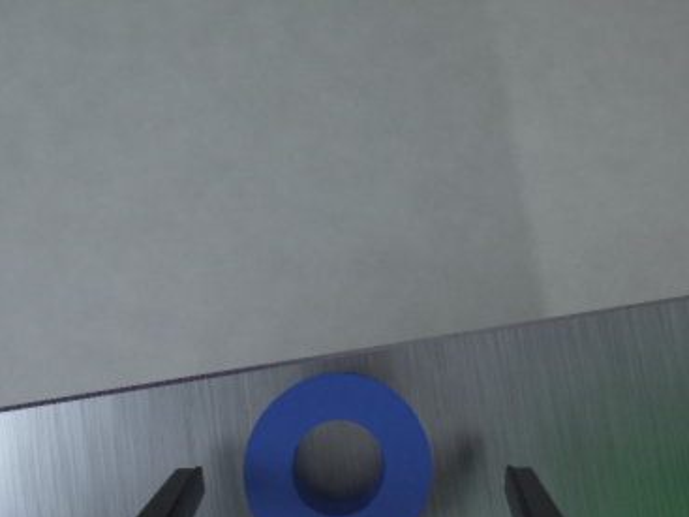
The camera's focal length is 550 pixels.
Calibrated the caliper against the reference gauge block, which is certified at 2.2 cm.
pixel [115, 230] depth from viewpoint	108.6 cm.
